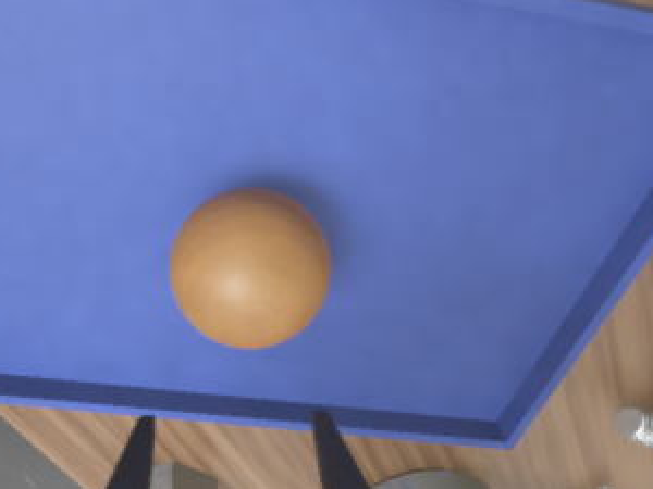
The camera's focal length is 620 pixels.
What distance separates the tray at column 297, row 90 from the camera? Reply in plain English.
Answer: The depth is 16.5 centimetres.
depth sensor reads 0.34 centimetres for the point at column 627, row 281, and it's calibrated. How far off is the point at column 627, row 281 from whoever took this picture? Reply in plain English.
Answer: About 20.7 centimetres, going by the photo. Is 0.34 centimetres a typo?
